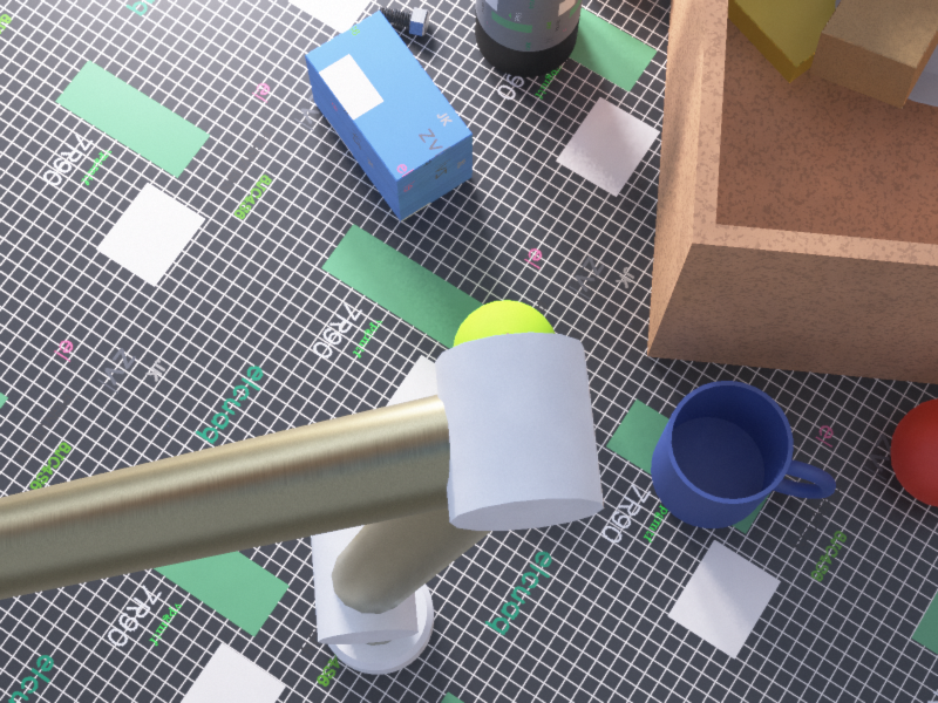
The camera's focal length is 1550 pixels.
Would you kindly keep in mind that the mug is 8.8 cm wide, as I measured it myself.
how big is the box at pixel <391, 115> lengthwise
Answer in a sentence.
Along its longest axis, the box at pixel <391, 115> measures 11.7 cm.
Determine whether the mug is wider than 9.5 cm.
no
